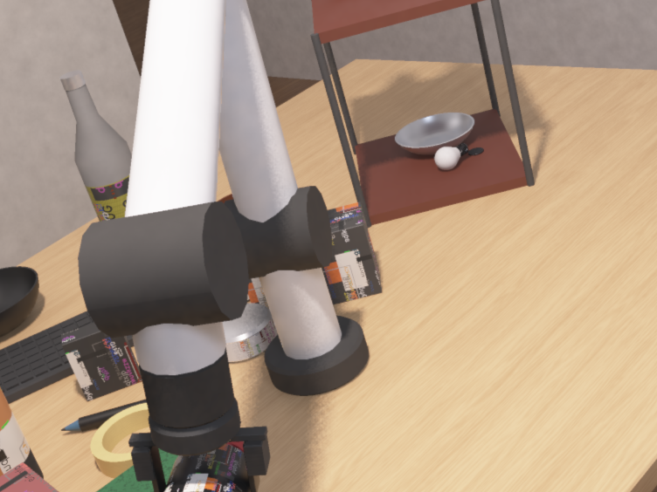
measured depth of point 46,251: 1766 millimetres.
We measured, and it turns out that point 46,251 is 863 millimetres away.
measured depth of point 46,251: 863 millimetres.
